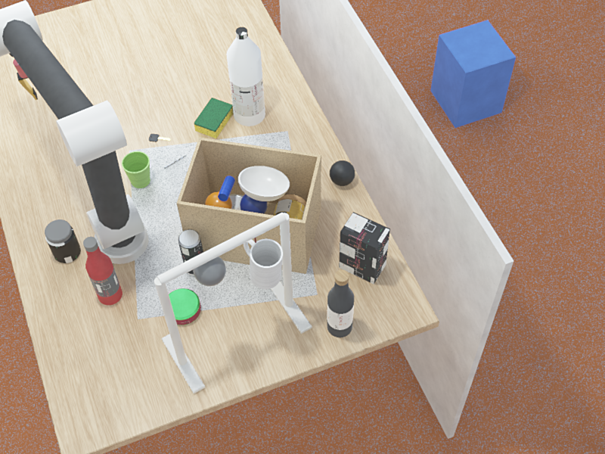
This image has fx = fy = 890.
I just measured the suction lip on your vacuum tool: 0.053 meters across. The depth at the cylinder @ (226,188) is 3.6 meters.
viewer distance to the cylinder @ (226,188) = 3.6 meters
